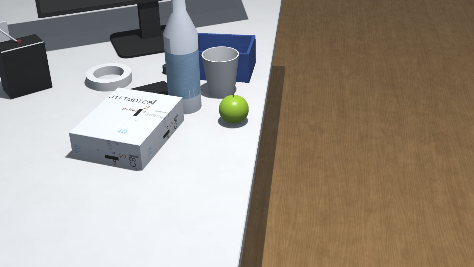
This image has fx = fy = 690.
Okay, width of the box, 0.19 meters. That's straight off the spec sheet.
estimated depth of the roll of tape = 1.67 meters
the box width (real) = 0.19 meters
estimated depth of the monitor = 1.91 meters
